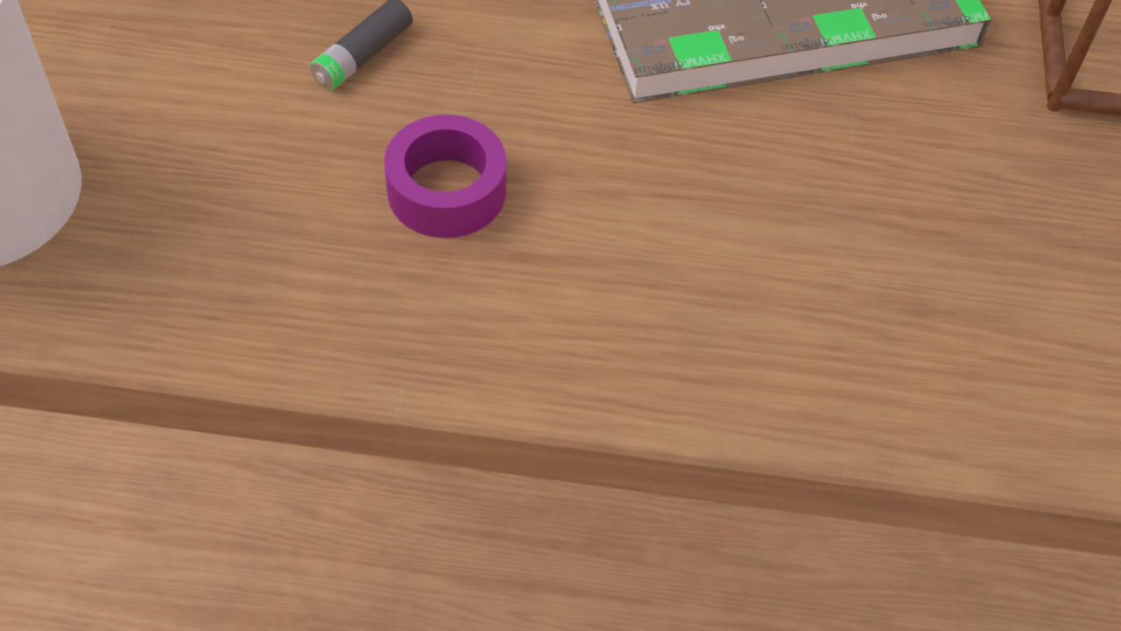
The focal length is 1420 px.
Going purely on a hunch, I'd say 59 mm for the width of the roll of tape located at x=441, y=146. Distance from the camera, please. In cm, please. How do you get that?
Physical span ≈ 4.6 cm
Edge pixels: (385, 176), (505, 176)
Apparent span = 505 − 385 = 120 px
Depth = focal length × physical span / apparent span = 1420 × 4.6 / 120 = 54.4 cm
